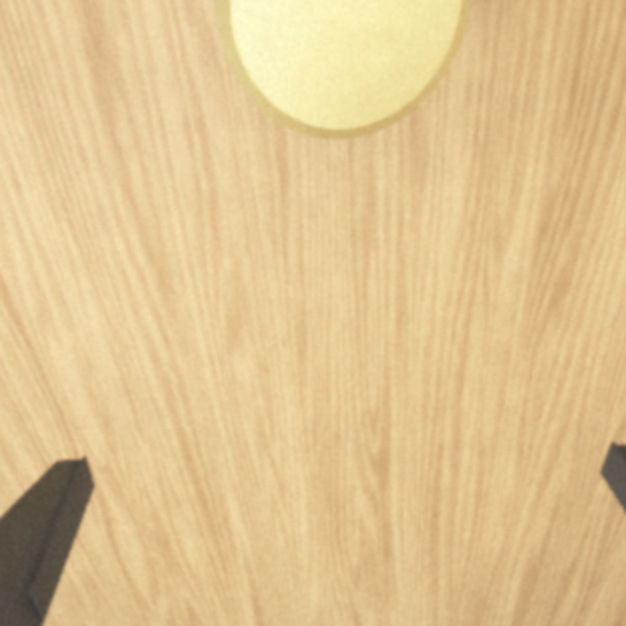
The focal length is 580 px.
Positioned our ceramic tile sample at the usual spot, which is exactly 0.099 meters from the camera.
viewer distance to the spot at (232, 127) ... 0.285 meters.
